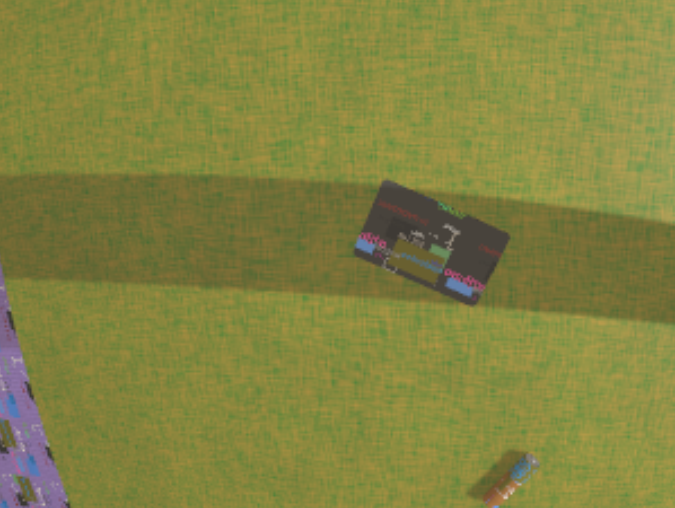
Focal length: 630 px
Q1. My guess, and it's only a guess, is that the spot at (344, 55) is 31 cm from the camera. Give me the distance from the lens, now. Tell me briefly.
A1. Estimated at 36.5 cm.

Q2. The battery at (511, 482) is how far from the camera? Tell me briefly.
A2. 41.3 cm or so.

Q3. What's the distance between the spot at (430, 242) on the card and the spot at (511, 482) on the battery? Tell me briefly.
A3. Just about 18.3 cm.

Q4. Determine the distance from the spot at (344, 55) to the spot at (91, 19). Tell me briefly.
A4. I get 17.7 cm.

